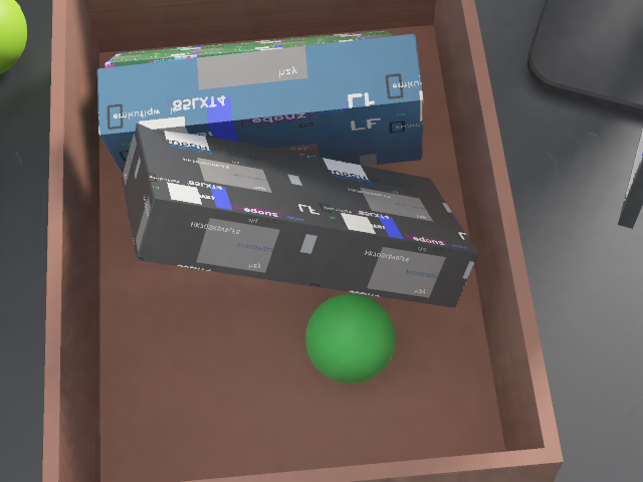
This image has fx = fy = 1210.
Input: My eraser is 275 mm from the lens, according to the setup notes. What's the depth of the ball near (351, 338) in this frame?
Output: roughly 710 mm
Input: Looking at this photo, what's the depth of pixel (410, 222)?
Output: roughly 671 mm
